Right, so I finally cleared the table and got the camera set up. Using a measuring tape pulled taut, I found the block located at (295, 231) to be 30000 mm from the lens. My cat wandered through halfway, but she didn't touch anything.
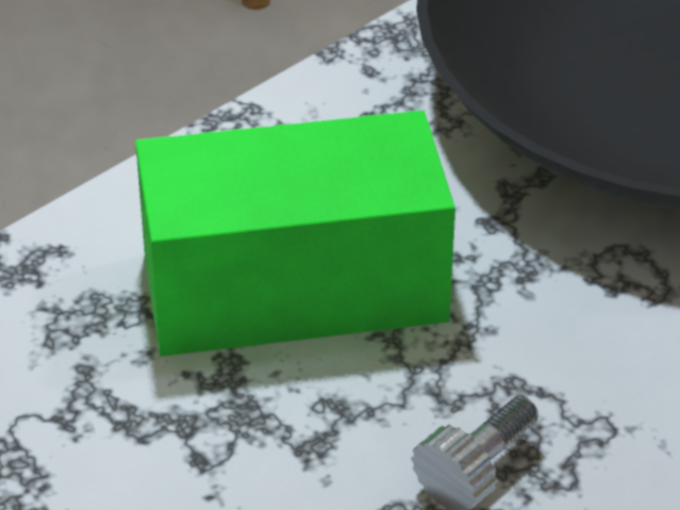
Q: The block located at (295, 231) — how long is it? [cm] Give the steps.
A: 30000 mm can't be right, so I'll go by the picture.
Depth ≈ 50.0 cm
Endpoints: (144, 248), (454, 214)
Span in pixels = √((454 - 144)² + (248 - 214)²) = 312 px
Focal length ≈ 2110 px
Physical span = depth × span in pixels / focal length = 50.0 × 312 / 2110 = 7.4 cm
